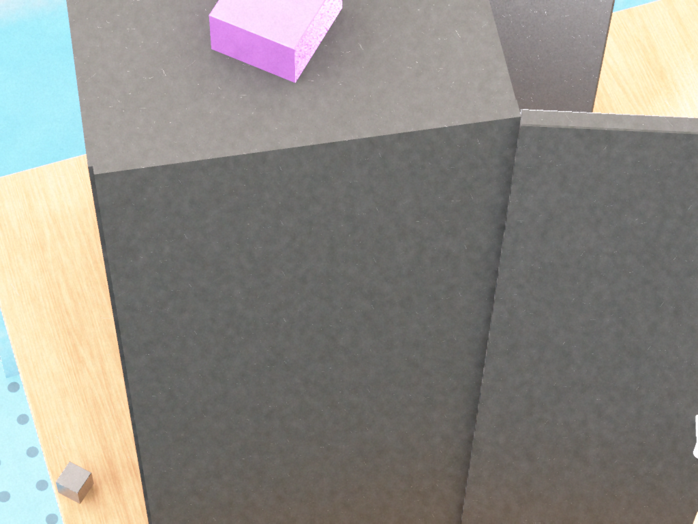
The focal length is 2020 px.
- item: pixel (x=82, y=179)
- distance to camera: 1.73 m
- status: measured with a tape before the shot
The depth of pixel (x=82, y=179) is 1.73 m.
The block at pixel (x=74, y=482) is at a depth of 1.56 m.
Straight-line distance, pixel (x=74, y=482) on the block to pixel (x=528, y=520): 0.35 m.
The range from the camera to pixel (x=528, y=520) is 1.52 m.
